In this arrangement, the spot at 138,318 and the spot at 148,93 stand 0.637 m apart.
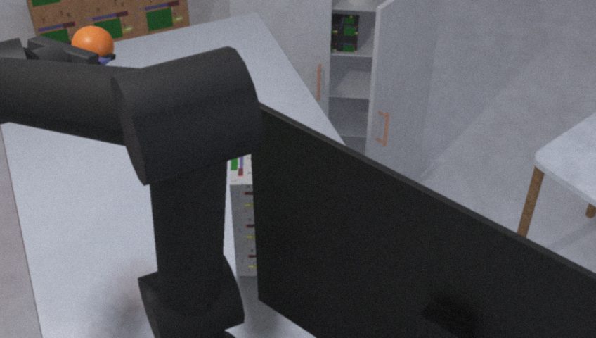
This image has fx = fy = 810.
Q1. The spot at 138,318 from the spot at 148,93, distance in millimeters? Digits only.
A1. 637

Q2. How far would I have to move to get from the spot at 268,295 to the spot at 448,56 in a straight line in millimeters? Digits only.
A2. 2274

